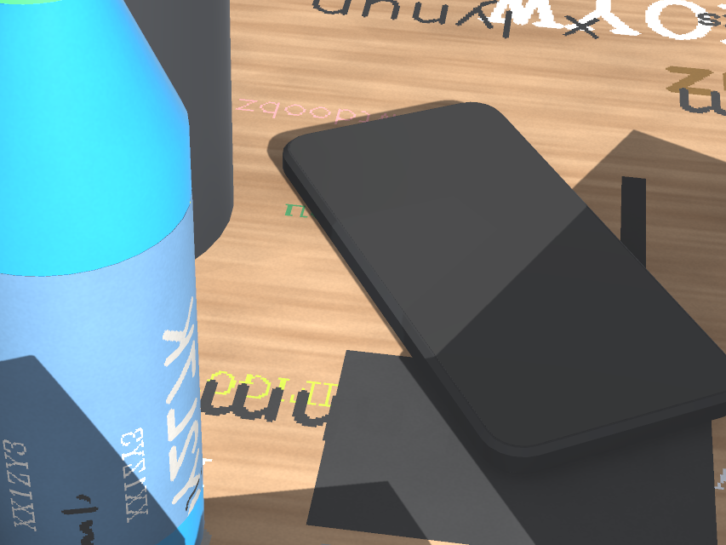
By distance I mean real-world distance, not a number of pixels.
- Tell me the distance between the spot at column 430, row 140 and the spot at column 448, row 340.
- 9.3 cm
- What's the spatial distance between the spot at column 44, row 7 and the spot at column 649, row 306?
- 20.3 cm
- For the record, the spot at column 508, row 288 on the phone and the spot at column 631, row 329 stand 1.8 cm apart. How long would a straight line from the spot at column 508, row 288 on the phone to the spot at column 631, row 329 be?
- 1.8 cm
